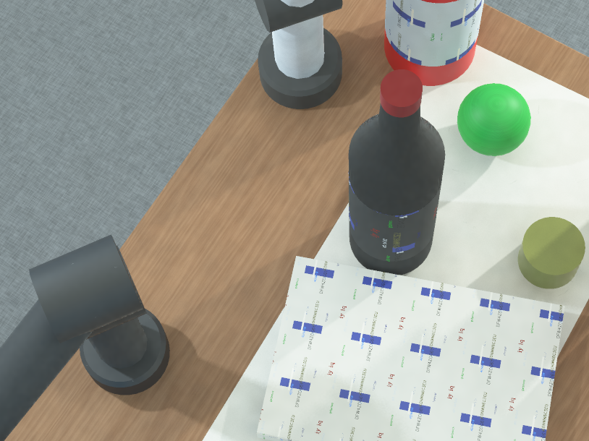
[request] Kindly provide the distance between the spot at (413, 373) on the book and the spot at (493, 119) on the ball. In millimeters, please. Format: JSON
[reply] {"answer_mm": 237}
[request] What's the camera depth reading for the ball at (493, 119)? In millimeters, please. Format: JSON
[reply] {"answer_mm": 1224}
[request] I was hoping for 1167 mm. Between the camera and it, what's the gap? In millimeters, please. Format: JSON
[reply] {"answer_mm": 1224}
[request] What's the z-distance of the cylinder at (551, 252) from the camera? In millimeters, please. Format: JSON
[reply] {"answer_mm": 1202}
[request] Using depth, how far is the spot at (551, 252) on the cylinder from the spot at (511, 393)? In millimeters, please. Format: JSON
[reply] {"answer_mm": 128}
